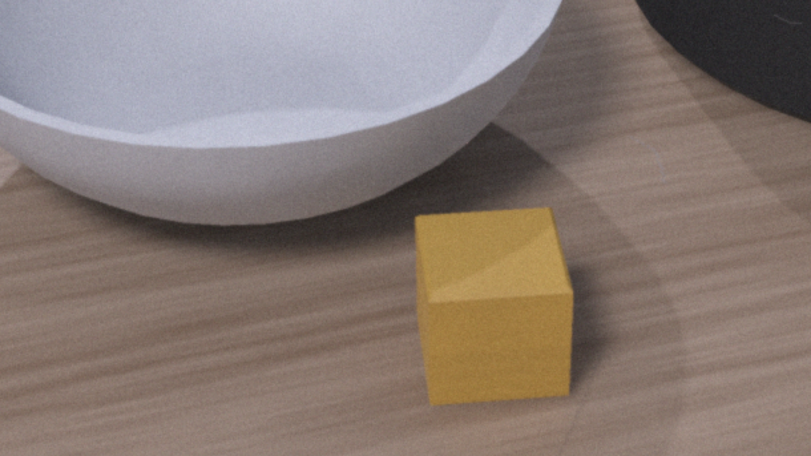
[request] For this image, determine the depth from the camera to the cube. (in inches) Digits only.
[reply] 13.3
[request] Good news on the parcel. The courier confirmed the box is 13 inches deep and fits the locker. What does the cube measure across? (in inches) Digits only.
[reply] 1.1
